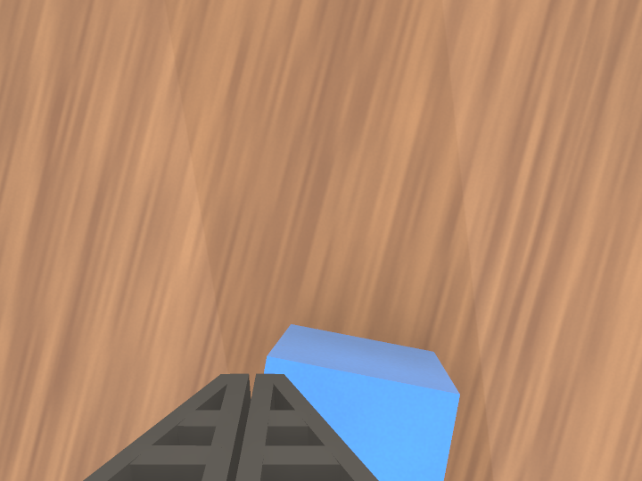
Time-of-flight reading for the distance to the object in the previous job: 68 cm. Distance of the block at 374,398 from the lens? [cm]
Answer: 12.2
